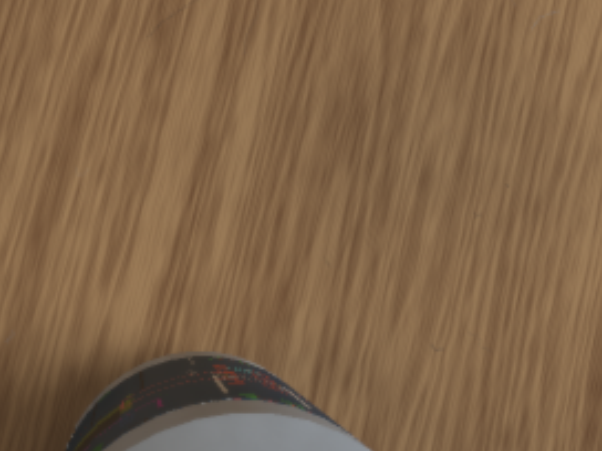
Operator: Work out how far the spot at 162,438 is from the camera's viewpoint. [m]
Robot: 0.159m from the camera.
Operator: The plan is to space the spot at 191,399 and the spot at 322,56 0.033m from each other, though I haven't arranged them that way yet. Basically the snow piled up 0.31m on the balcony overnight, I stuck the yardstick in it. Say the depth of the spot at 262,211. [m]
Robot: The depth is 0.275m.
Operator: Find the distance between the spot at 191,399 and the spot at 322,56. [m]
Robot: 0.125m
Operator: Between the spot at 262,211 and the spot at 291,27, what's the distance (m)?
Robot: About 0.05m.
